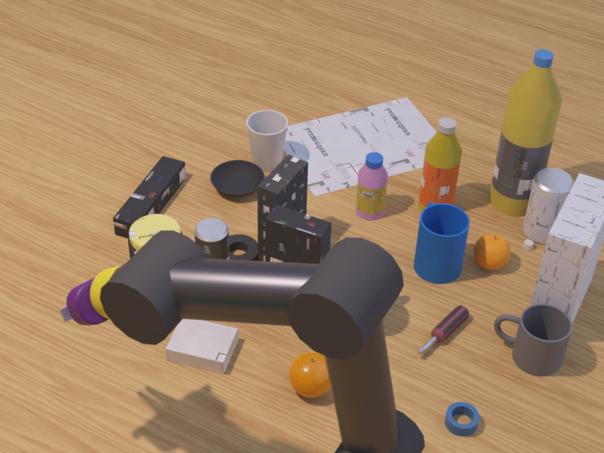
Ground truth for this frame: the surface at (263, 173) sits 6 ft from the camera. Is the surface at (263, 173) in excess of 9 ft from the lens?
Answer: nope
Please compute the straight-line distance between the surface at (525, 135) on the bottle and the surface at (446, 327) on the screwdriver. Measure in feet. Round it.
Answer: 1 ft
